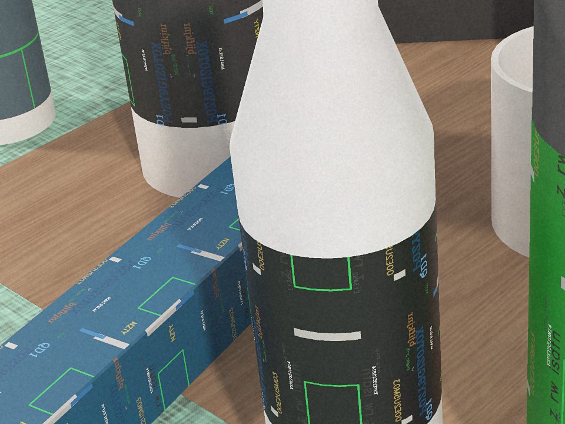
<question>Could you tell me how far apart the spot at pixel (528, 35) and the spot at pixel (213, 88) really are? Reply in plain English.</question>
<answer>Between the spot at pixel (528, 35) and the spot at pixel (213, 88), the distance is 14.4 cm.</answer>
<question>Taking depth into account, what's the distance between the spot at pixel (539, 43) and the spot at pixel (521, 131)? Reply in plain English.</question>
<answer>Taking depth into account, the spot at pixel (539, 43) and the spot at pixel (521, 131) are 19.7 cm apart.</answer>
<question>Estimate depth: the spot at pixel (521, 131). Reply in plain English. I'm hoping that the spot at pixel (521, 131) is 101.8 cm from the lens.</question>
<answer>The distance from the camera to the spot at pixel (521, 131) is 51.4 cm.</answer>
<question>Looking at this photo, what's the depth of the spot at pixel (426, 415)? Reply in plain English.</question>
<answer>Measured from the camera, the spot at pixel (426, 415) is 39.9 cm away.</answer>
